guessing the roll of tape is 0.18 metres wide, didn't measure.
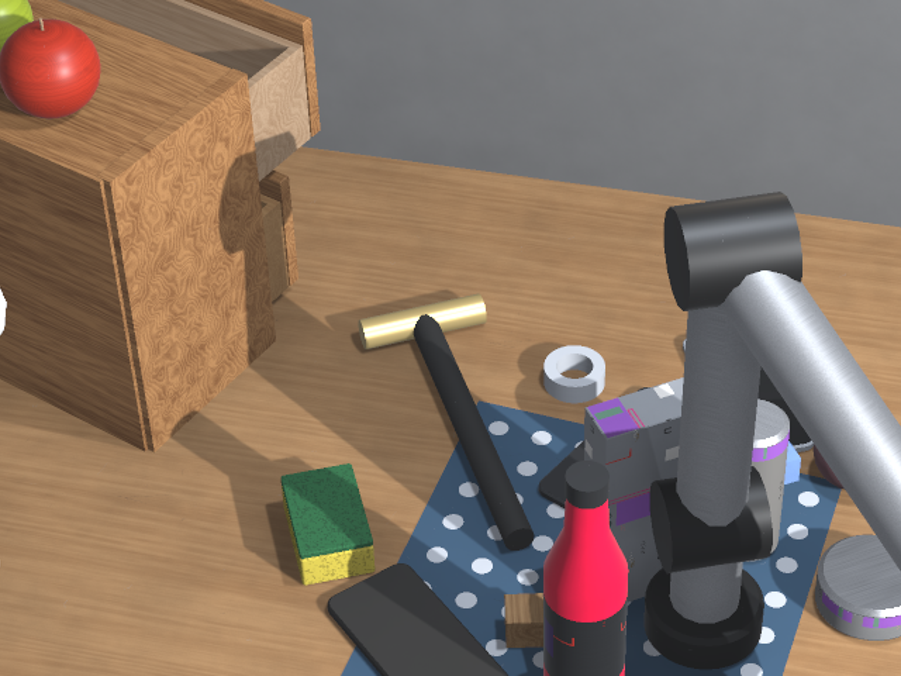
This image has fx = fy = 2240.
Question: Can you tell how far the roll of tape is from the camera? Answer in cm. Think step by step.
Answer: True span ≈ 5.2 cm
Opposite edges: (544, 373), (604, 373)
Span in pixels = 604 - 544 = 60 px
Distance = focal length * true span / span in pixels = 2240 * 5.2 / 60 = 194.1 cm
